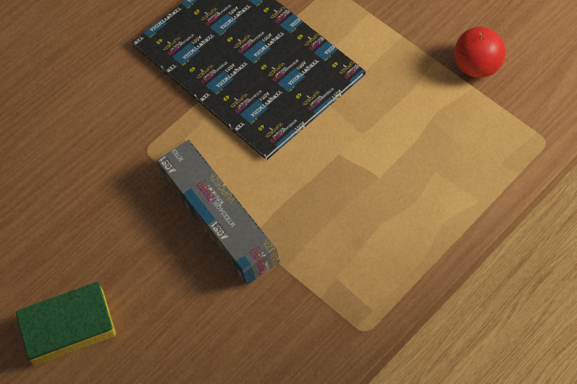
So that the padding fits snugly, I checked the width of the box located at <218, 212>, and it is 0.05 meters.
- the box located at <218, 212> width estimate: 0.05 meters
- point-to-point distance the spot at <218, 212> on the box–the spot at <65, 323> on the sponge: 0.21 meters
